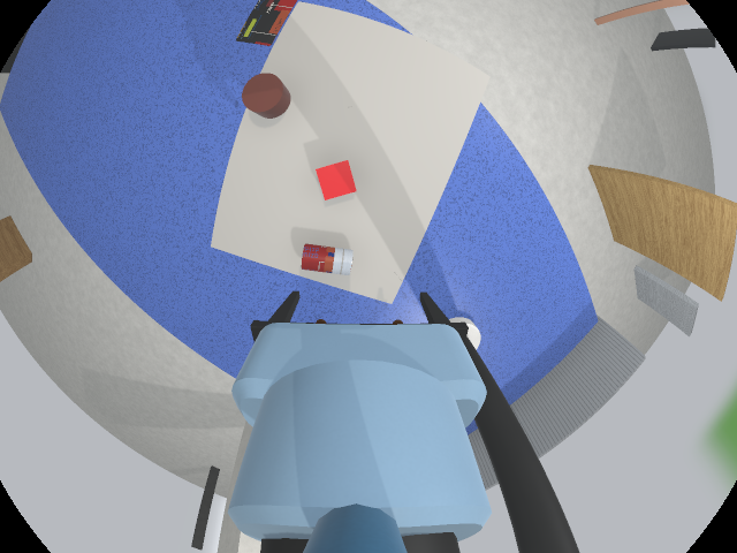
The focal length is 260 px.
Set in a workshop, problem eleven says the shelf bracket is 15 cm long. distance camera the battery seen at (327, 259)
Approximately 31.1 cm.
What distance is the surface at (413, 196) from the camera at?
Approximately 32 cm.
